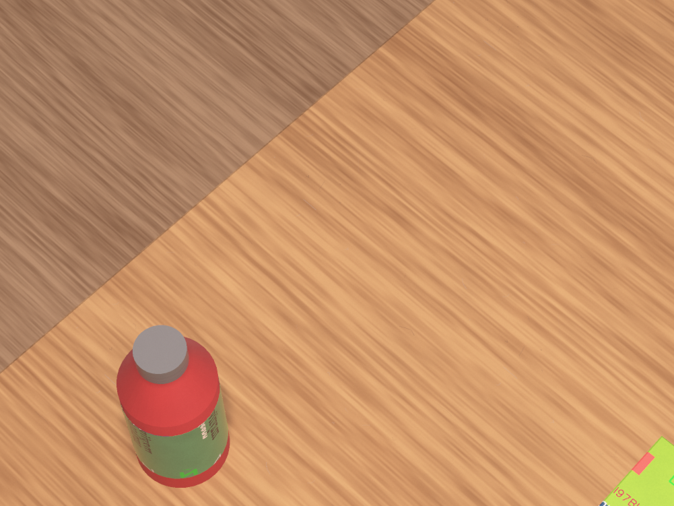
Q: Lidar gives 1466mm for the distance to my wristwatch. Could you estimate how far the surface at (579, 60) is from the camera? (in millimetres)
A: ~1253mm
